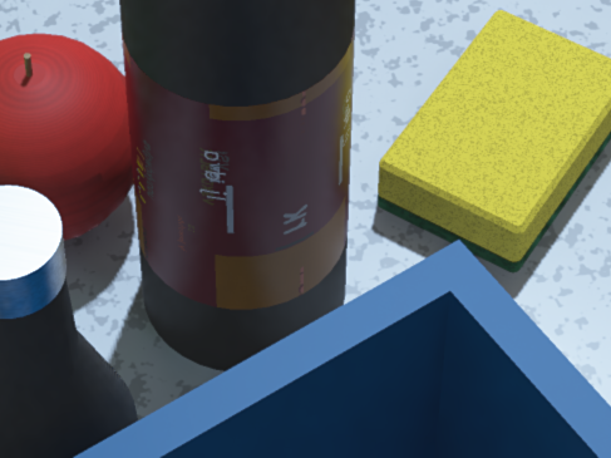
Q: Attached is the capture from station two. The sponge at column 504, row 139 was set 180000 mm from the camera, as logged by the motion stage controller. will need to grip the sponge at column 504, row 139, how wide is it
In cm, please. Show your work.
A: 180000 mm can't be right, so I'll go by the picture.
Distance: about 87.2 cm
Endpoints: (435, 88), (576, 187)
Apparent size = sqrt((576 - 435)^2 + (187 - 88)^2) = 172 px
Focal length: about 2280 px
Actual size = distance * apparent size / focal length = 87.2 * 172 / 2280 = 6.6 cm
